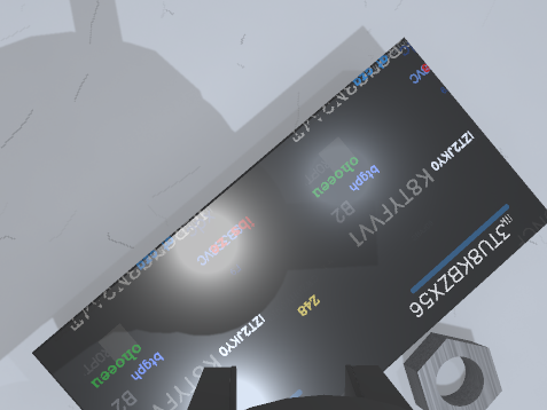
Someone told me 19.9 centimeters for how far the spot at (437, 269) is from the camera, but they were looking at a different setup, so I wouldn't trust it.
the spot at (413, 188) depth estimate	23.2 centimeters.
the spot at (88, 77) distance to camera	26.4 centimeters.
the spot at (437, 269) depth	23.2 centimeters.
